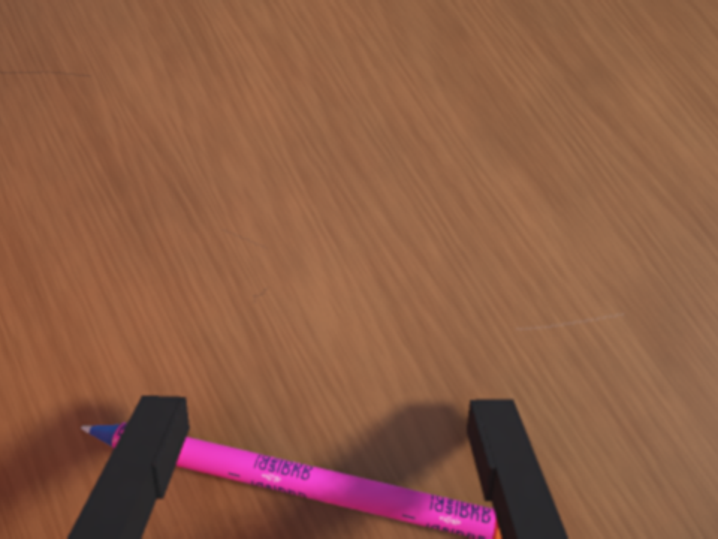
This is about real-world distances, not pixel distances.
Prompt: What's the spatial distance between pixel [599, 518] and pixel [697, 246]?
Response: 3.4 in.

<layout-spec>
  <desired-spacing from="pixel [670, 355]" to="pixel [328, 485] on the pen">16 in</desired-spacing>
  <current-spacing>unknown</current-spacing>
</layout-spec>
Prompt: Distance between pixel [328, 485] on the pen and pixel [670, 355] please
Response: 4.2 in.

